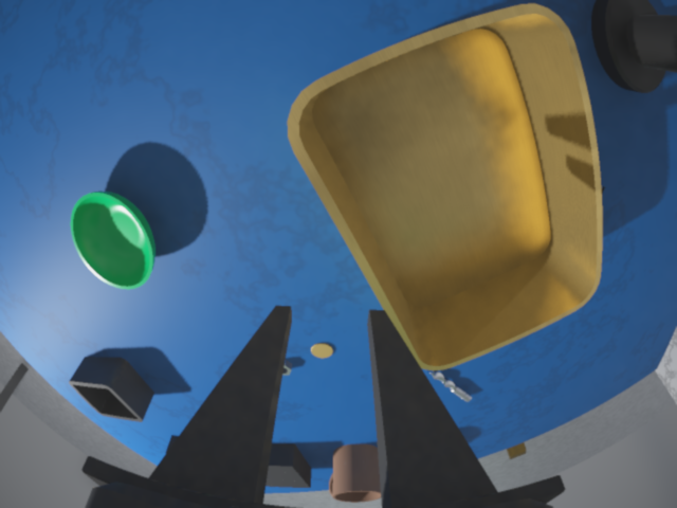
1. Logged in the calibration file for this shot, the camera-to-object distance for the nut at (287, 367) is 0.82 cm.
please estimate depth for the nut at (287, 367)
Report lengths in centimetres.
0.82 cm can't be right. It looks like about 30.5 cm.
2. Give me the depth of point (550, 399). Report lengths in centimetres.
38 cm
